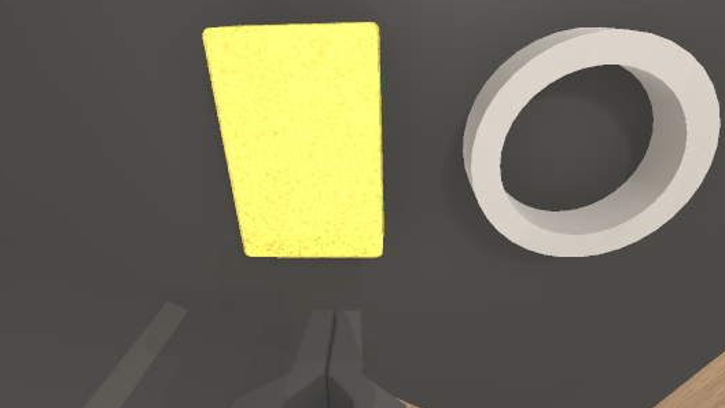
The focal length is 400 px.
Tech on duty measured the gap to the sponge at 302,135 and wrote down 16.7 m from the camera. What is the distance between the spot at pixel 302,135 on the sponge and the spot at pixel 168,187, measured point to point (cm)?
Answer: 9.5 cm
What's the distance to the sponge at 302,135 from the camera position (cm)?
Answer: That 16.7 m doesn't fit this picture. I'd estimate 16.7 cm.
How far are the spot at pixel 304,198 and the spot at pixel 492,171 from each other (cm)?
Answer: 8.4 cm
